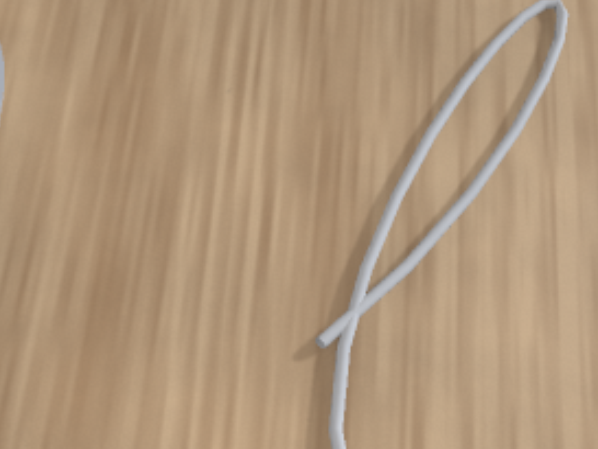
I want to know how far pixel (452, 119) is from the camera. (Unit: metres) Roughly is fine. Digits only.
0.38
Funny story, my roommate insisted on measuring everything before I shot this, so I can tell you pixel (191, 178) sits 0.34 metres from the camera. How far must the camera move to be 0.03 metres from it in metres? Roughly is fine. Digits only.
0.31
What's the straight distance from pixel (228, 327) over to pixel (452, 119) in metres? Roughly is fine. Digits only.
0.12
